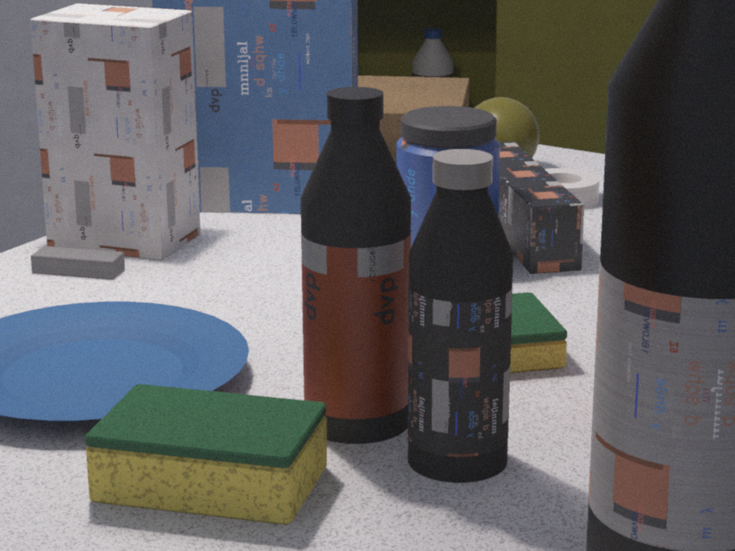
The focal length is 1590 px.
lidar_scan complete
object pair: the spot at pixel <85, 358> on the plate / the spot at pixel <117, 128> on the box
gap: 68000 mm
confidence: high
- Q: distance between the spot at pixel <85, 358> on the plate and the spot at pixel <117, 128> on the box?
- Roughly 227 mm. The 68000 mm figure must have the wrong number or unit.
